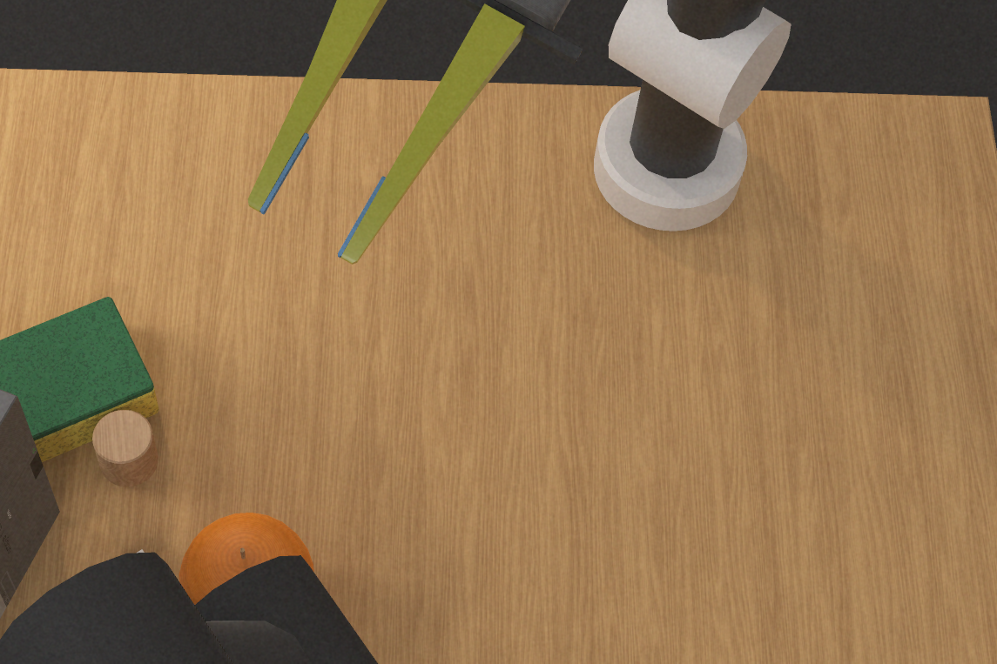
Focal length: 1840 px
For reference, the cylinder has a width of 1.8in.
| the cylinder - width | 1.8in |
